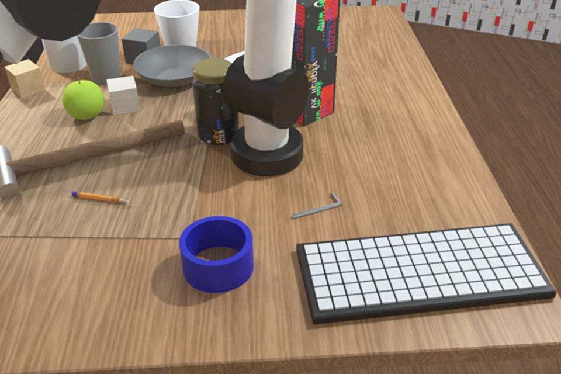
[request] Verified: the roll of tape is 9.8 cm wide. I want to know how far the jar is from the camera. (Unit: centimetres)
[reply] roughly 110.5 centimeters
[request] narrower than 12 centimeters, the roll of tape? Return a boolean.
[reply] true
